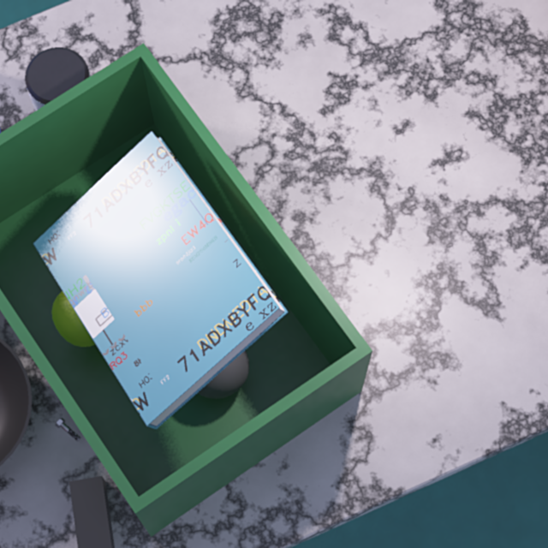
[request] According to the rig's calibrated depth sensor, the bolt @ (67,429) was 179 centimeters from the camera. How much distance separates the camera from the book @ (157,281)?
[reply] 164 centimeters
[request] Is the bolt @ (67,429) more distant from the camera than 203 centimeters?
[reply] nope
